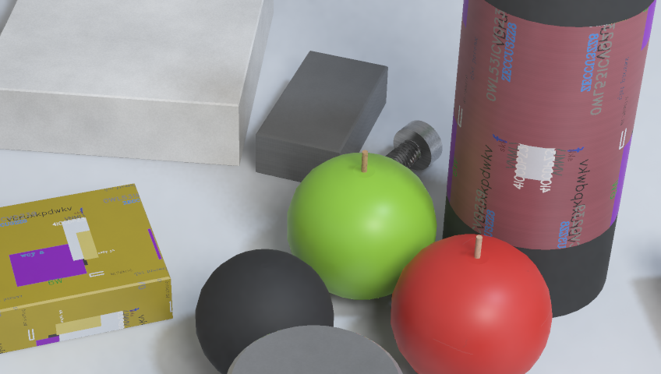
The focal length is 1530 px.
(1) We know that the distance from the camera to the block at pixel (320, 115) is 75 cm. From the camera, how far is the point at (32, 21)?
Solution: About 78.9 cm
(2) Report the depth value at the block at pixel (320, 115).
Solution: 75 cm
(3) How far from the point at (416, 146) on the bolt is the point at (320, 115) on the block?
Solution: About 4.9 cm
